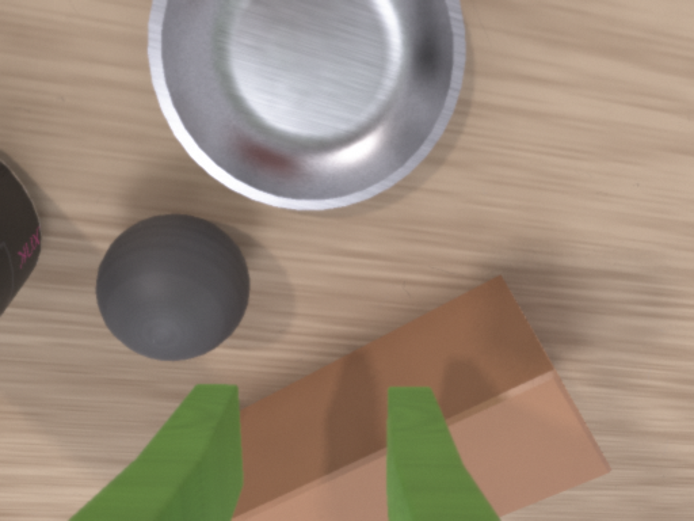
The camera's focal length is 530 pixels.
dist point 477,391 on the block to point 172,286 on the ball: 3.6 inches
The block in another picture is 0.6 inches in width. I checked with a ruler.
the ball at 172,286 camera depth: 5.4 inches
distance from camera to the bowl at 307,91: 5.7 inches
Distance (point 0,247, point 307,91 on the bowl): 3.6 inches
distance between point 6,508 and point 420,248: 8.7 inches
